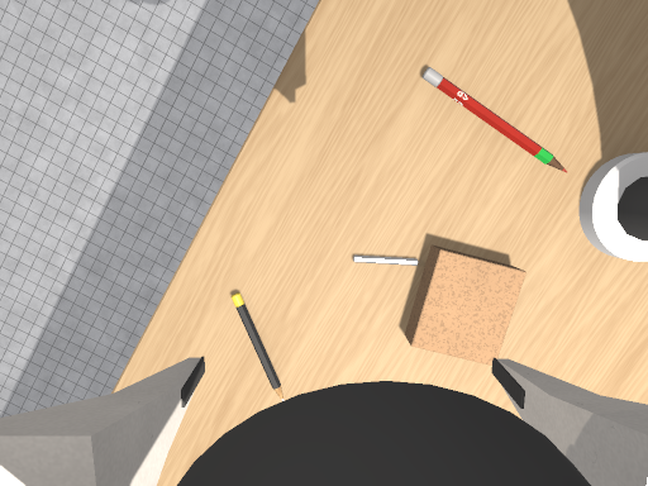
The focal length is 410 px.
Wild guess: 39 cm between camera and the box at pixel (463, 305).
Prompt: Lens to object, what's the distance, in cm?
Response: 33.5 cm

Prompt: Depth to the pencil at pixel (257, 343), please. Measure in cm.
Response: 35.7 cm

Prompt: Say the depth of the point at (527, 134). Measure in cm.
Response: 34.3 cm

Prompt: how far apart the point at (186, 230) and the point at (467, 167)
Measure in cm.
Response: 97 cm

